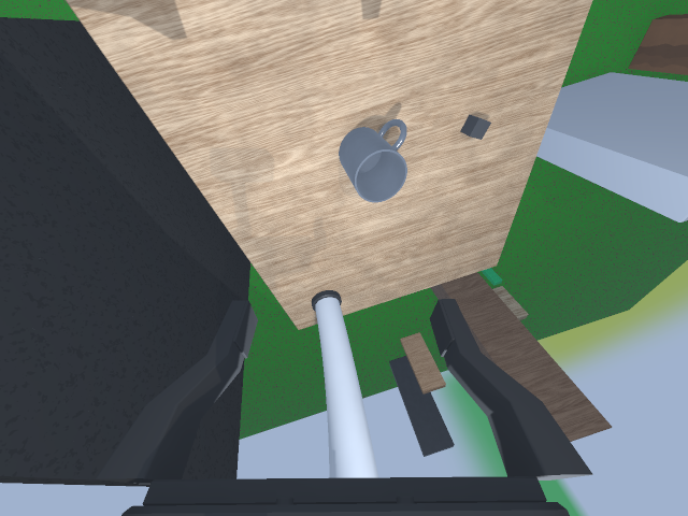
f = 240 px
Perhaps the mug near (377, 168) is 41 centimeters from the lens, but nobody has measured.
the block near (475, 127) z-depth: 45 centimeters
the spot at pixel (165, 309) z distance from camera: 53 centimeters
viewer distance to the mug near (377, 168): 47 centimeters
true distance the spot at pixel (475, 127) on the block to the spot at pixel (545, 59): 16 centimeters
